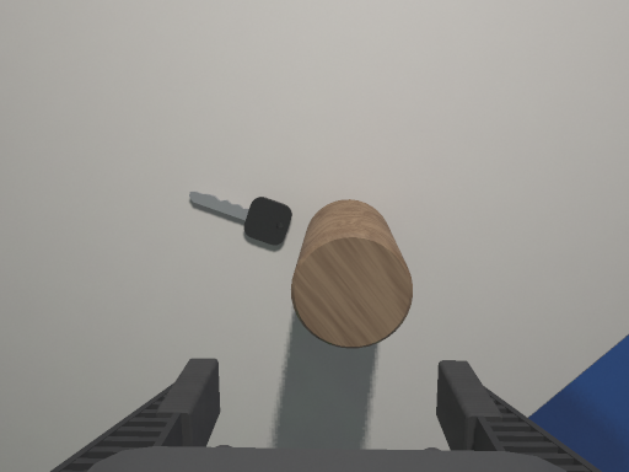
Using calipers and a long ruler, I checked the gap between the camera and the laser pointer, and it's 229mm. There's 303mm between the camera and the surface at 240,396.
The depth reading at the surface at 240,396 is 303mm.
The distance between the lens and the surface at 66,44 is 261mm.
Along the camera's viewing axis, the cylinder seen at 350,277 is 193mm out.
